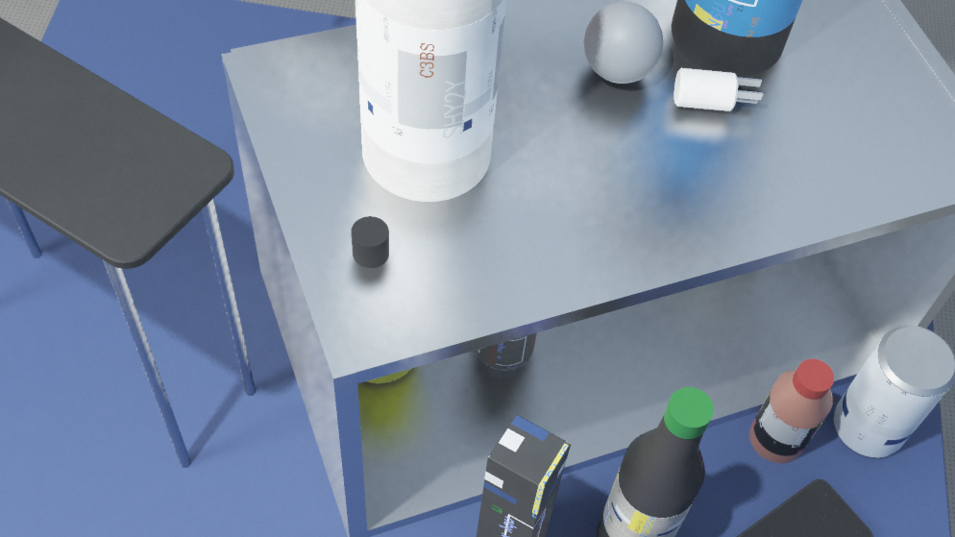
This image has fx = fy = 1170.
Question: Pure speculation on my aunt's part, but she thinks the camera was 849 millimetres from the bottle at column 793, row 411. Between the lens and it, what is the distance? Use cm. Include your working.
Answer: True span ≈ 4.9 cm
Endpoints: (769, 393), (819, 427)
Span in the image = √((819 - 769)² + (427 - 393)²) = 60 px
Distance from the camera = focal length · true span / span in the image = 1170 · 4.9 / 60 = 95.5 cm
